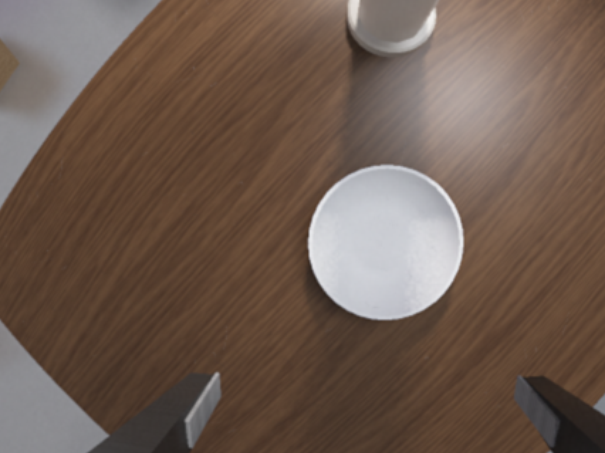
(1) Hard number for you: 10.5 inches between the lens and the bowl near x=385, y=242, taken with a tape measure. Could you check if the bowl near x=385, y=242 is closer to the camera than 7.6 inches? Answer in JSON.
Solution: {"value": false}
